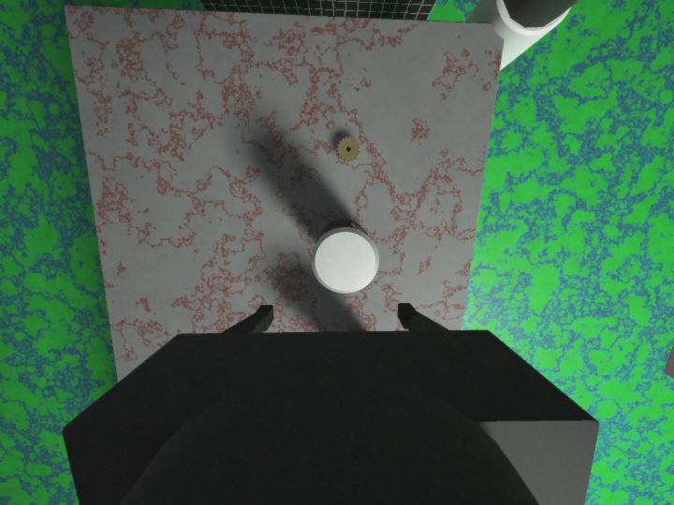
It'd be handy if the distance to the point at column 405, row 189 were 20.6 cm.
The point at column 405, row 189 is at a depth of 35.5 cm.
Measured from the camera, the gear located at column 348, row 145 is 33.3 cm away.
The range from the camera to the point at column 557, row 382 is 111.5 cm.
